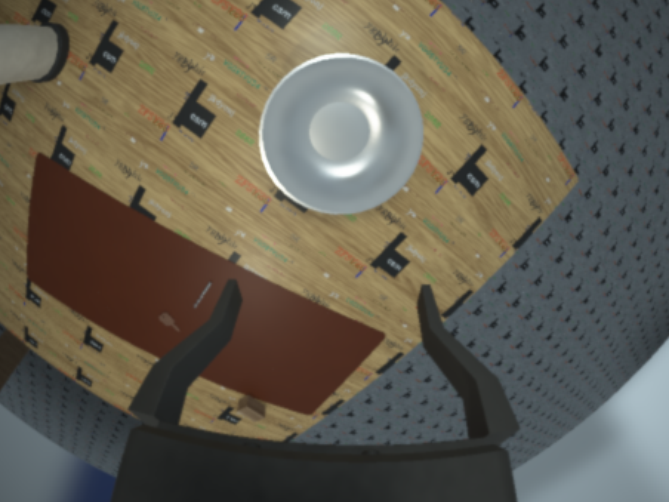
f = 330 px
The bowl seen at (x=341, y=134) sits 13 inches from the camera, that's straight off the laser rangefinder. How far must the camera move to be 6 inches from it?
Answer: That comes to 7 inches.
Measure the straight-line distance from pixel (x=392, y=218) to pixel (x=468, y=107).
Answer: Straight line: 6.3 inches.
